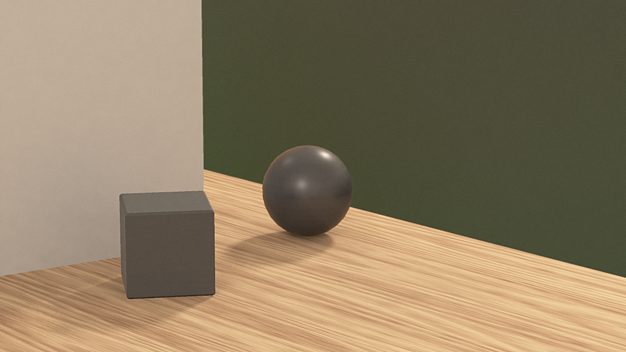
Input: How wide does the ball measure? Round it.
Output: 2 inches
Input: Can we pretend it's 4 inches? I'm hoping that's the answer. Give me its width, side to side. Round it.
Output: 2 inches
